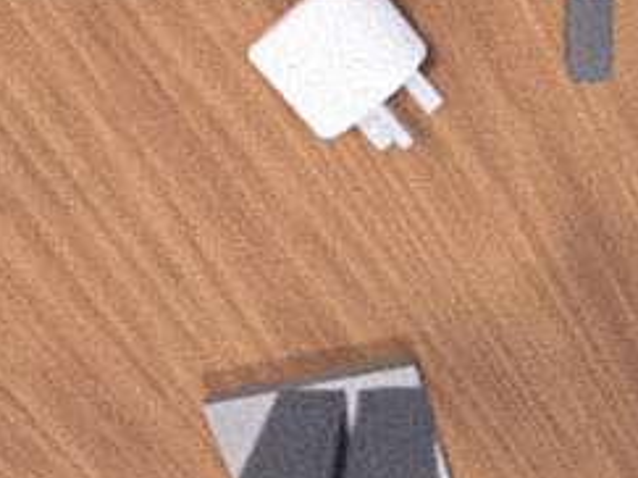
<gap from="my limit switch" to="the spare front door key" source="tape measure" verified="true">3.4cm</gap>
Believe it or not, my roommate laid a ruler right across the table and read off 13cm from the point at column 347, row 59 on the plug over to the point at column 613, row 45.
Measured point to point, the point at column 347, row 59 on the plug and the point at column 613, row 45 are 13cm apart.
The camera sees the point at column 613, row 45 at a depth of 40.5cm.
